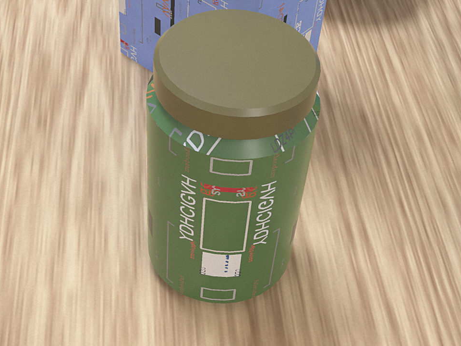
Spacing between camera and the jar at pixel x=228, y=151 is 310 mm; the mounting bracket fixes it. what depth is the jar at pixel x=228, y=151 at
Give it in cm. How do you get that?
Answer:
Depth ≈ 31.0 cm, as given
So the depth is 31.0 cm.
